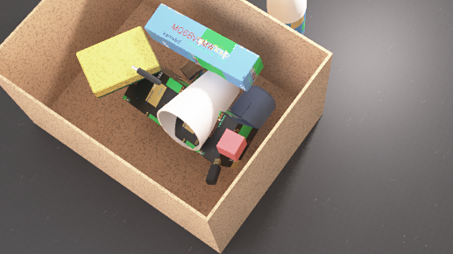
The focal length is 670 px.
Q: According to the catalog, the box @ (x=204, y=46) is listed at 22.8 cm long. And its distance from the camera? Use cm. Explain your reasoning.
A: Actual span ≈ 22.8 cm (your figure)
Edge pixels: (151, 17), (257, 76)
Span in the image = √((257 − 151)² + (76 − 17)²) = 121 px
Distance from the camera = focal length × actual span / span in the image = 670 × 22.8 / 121 = 126.2 cm
